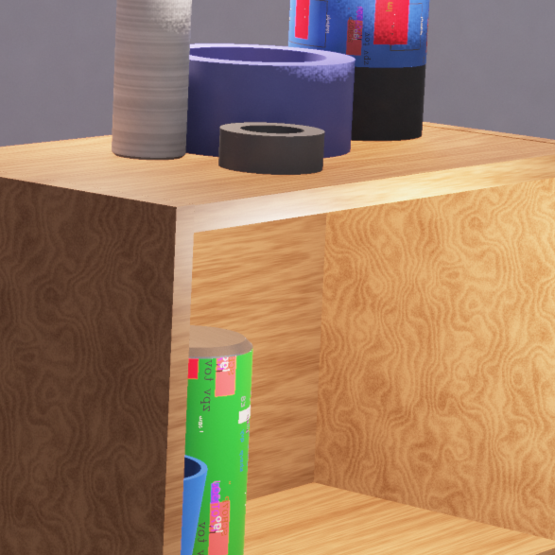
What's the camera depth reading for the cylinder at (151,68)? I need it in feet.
It's roughly 4.5 feet from the lens.
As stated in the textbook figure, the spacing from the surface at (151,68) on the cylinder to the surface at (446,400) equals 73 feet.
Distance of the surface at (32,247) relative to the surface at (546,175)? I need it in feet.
approx 1 foot
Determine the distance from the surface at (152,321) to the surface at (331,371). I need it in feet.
They're about 1.3 feet apart.
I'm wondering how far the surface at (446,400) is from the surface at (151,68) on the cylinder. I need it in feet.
About 1 foot, going by the photo. Is 73 feet a typo?
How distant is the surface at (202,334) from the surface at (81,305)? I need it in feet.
Estimated: 0.6 feet.
